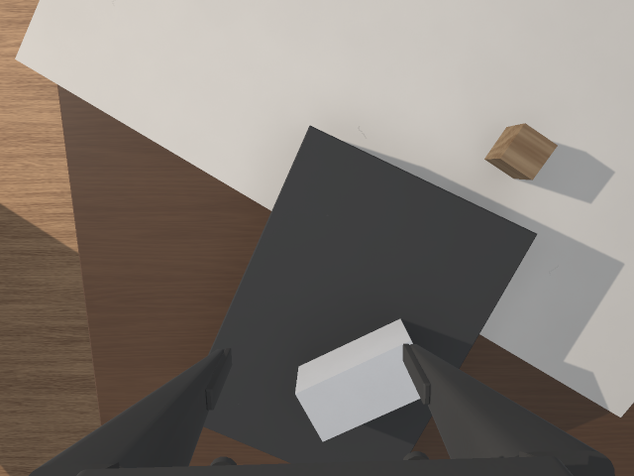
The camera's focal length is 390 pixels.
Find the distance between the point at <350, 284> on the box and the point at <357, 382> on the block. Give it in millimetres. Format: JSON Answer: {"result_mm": 54}
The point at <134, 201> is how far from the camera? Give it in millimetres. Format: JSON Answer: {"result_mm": 262}
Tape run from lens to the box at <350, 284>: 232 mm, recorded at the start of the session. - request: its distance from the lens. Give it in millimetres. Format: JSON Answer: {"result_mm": 232}
